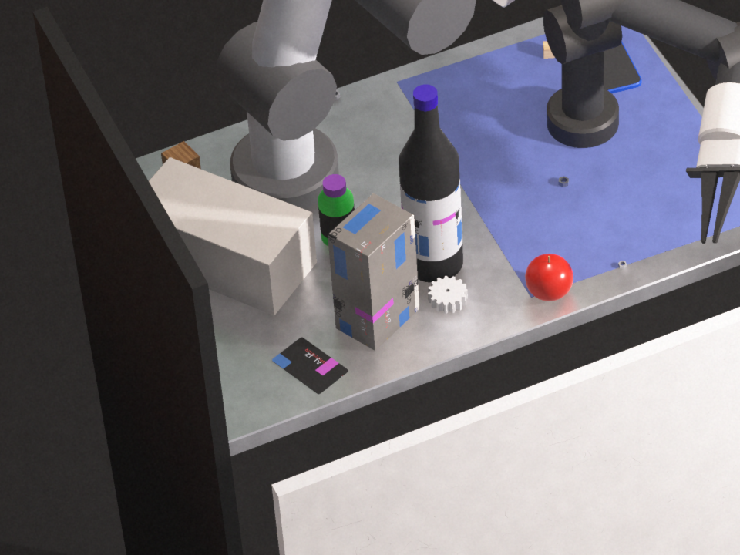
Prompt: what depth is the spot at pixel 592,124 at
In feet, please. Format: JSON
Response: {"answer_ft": 13.8}

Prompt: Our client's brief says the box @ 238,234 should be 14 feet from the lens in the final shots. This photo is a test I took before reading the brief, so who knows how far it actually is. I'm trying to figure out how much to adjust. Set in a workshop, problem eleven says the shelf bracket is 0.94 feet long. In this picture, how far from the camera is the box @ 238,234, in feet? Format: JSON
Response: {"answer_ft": 13.2}

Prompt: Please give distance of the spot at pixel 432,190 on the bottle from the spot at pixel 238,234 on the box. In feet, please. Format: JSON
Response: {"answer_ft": 0.9}

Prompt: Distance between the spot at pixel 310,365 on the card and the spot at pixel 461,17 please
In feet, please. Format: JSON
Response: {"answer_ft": 1.6}

